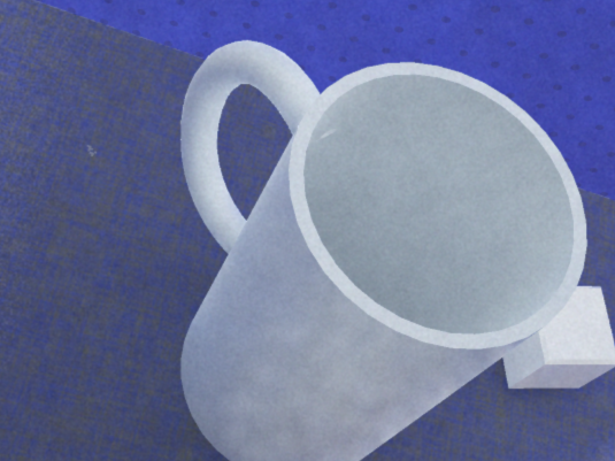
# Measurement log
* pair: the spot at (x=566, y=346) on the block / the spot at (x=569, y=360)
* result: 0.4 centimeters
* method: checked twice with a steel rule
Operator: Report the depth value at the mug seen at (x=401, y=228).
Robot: 25.2 centimeters
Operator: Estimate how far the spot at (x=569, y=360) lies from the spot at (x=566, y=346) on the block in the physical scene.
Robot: 0.4 centimeters
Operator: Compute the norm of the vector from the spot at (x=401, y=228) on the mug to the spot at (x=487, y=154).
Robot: 4.2 centimeters
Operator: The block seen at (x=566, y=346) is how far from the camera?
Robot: 28.1 centimeters
